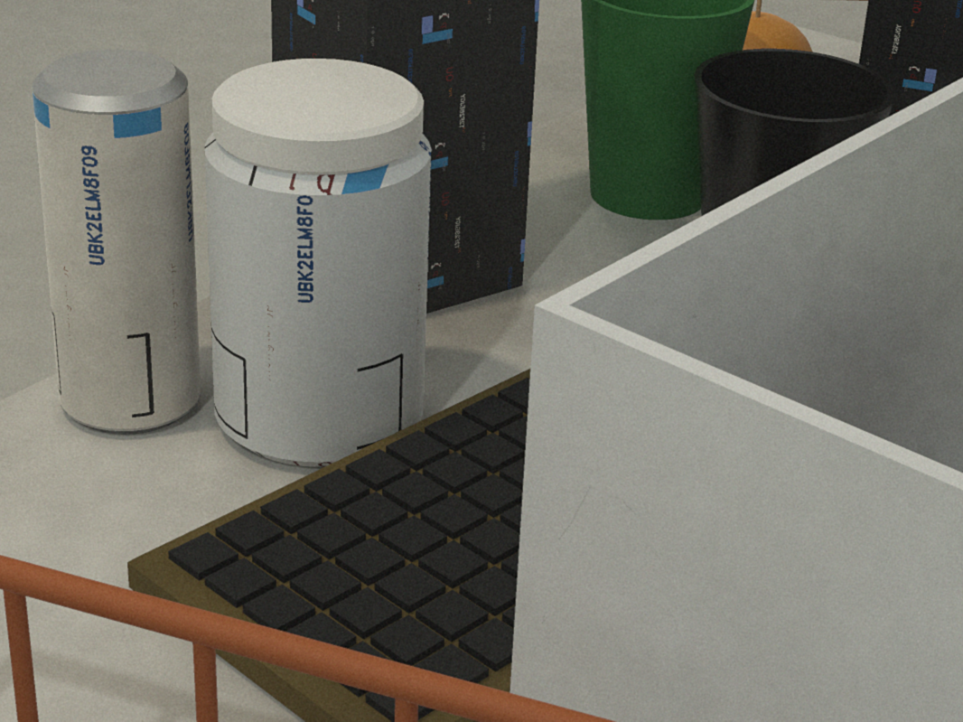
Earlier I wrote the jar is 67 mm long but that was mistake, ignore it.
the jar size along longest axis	146 mm
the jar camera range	613 mm
